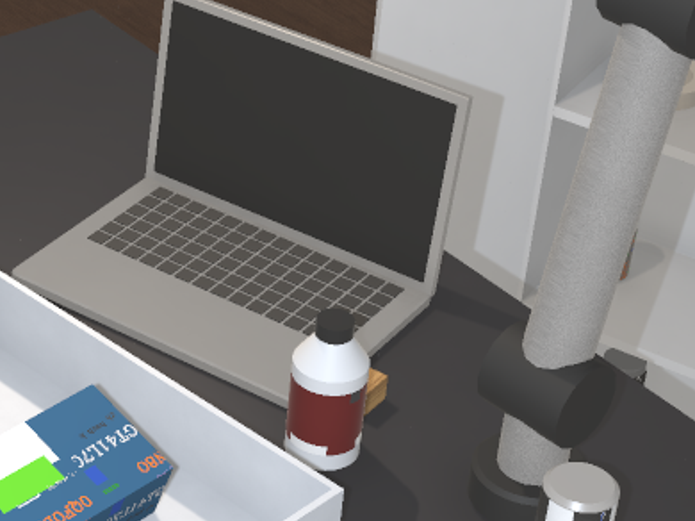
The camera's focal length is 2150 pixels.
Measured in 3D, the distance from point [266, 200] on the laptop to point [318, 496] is 1.4 feet.
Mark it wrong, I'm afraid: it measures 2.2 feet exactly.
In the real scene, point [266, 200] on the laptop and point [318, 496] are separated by 2.2 feet, point to point.
